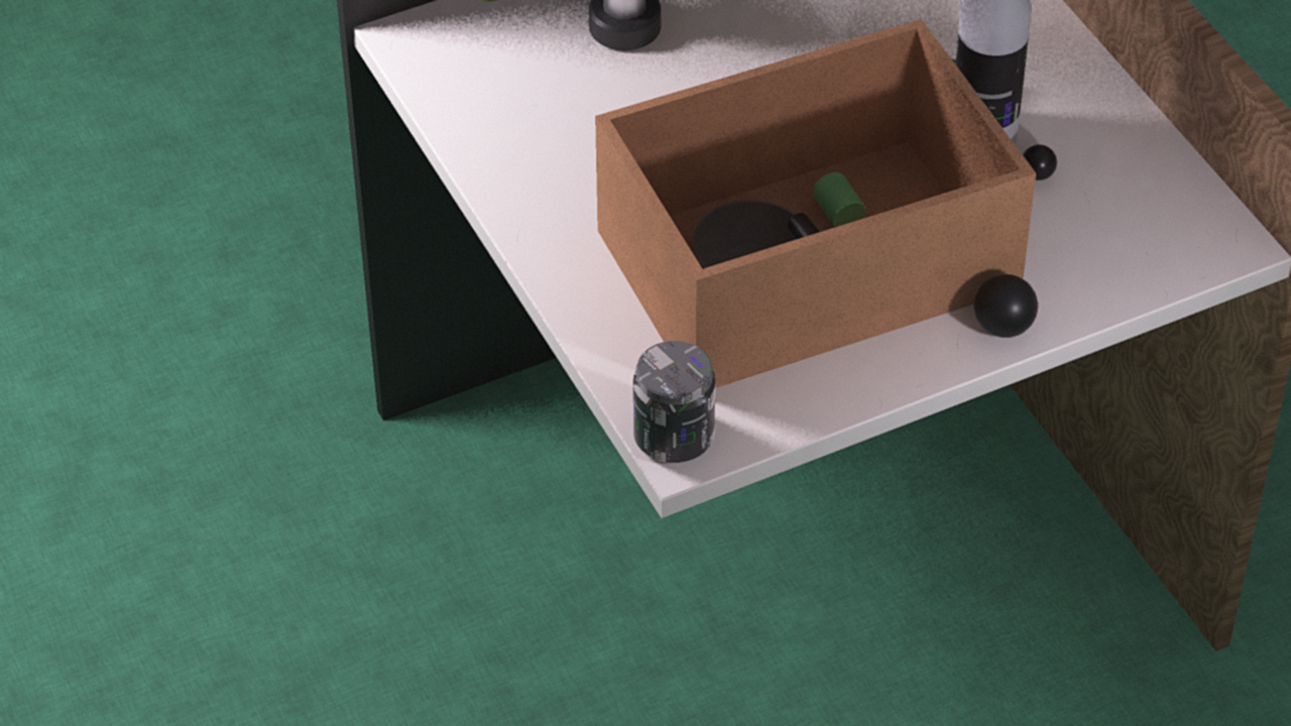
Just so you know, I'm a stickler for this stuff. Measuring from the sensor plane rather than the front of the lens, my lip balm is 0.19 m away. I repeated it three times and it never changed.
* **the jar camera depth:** 3.14 m
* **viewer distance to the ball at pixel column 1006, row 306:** 3.28 m
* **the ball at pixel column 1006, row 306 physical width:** 0.06 m
